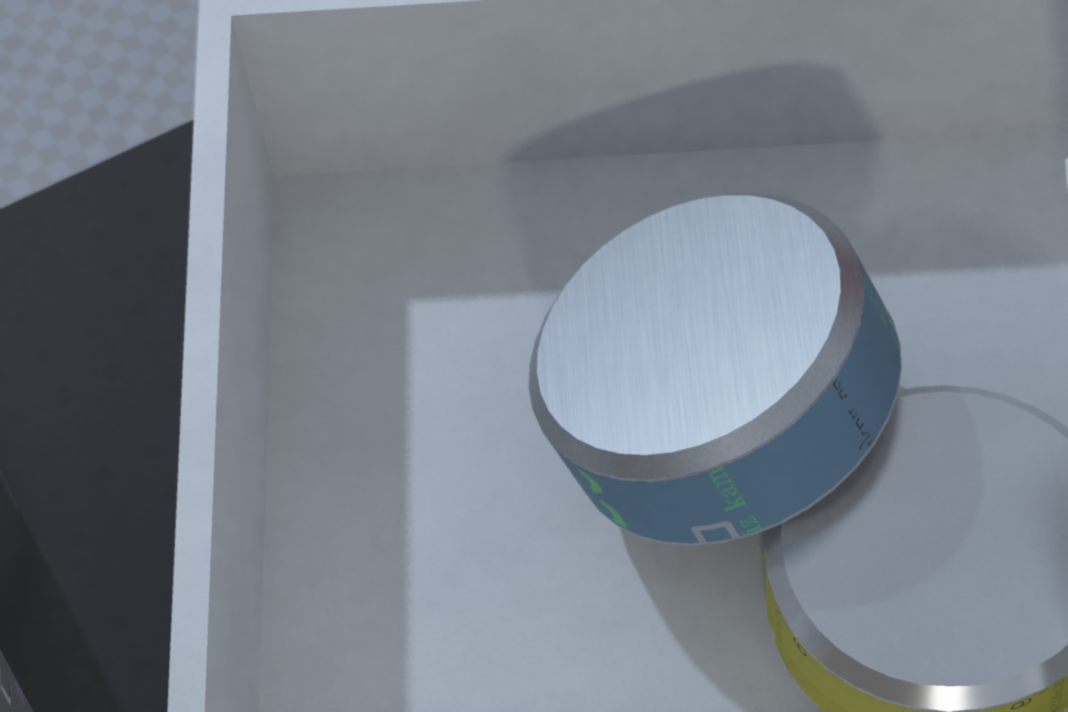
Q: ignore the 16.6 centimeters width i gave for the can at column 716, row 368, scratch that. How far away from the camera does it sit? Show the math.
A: Actual span ≈ 8.3 cm
Edges: (560, 457), (871, 282)
Span in the image = √((871 - 560)² + (457 - 282)²) = 357 px
Focal length ≈ 3210 px
Distance = focal length · actual span / span in the image = 3210 · 8.3 / 357 = 74.6 cm
